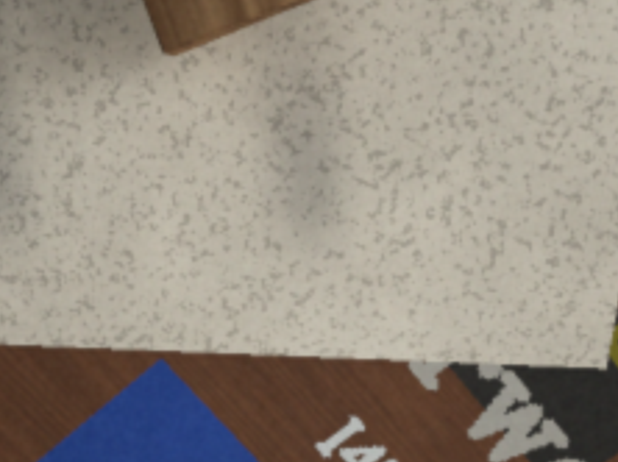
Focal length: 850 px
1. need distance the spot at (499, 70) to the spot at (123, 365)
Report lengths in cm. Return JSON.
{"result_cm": 11.9}
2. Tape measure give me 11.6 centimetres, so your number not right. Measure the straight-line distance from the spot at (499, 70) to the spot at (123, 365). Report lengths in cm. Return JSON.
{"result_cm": 11.6}
